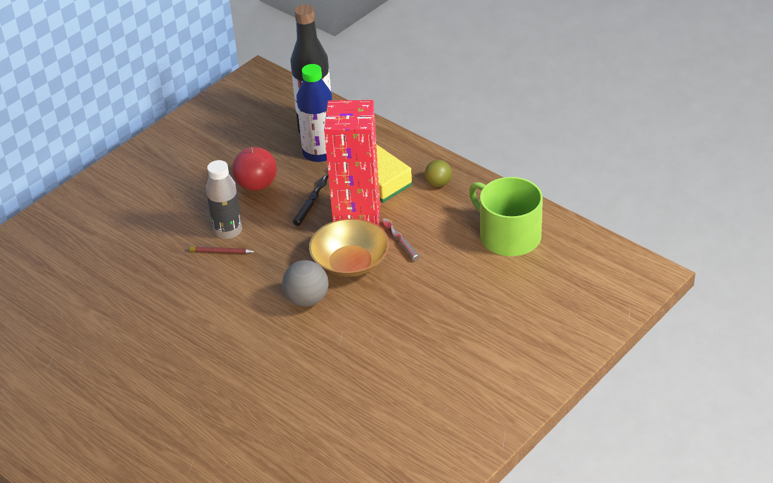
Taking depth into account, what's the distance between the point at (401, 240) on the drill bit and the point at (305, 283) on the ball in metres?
0.19

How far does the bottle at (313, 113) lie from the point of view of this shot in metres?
2.28

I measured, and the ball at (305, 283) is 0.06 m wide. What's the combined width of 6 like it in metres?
0.36

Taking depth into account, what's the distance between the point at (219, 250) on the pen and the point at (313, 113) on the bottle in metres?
0.25

